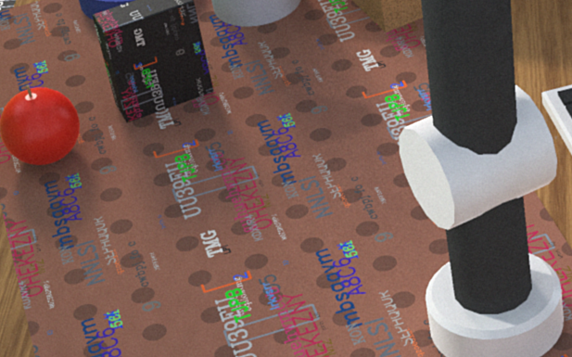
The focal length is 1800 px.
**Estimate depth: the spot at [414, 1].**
Approx. 146.7 centimetres.

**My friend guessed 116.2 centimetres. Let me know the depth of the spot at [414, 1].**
Approx. 146.7 centimetres.

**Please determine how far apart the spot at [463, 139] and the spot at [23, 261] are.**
Approx. 40.1 centimetres.

